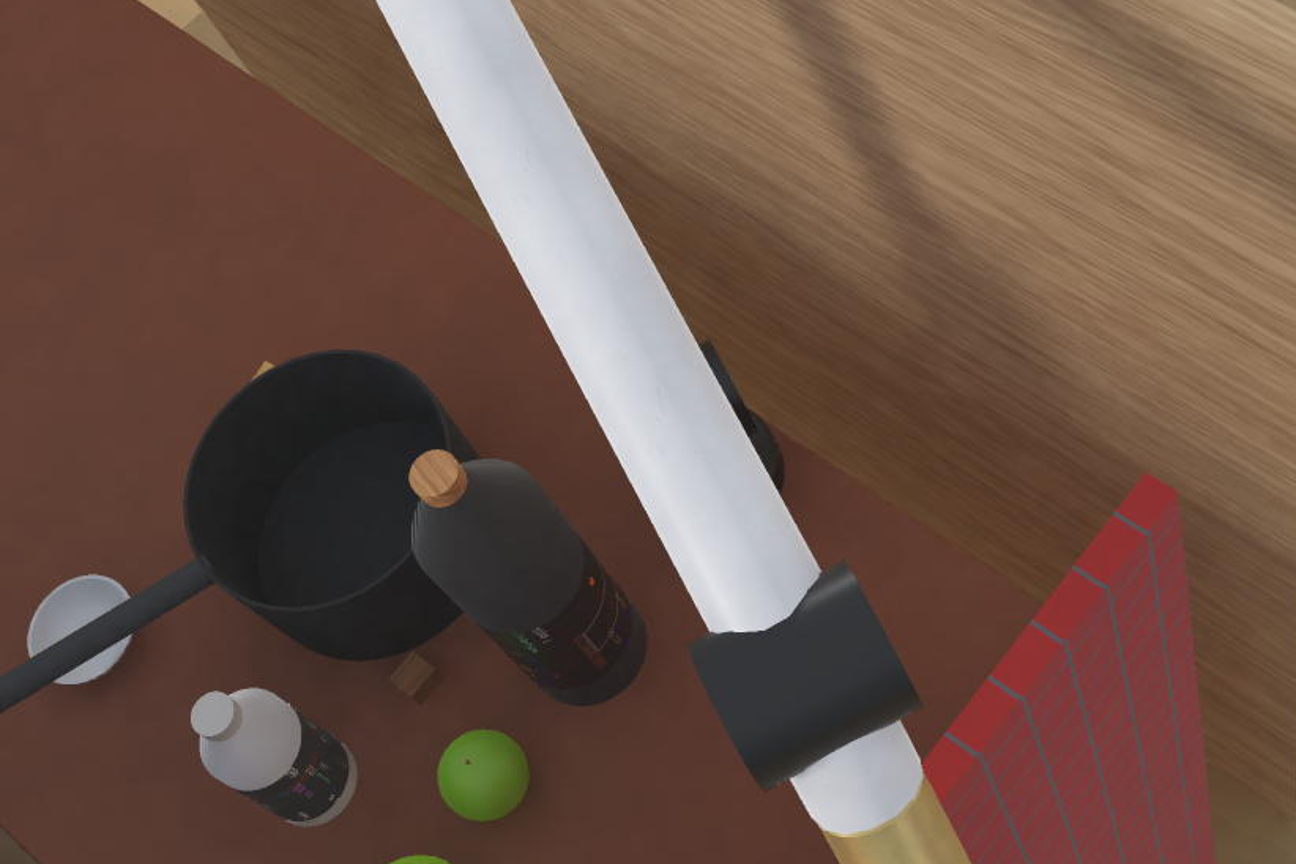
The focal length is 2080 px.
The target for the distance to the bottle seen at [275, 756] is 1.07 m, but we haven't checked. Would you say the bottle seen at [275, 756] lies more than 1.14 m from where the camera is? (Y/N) Y
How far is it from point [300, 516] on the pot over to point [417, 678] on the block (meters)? 0.18 m
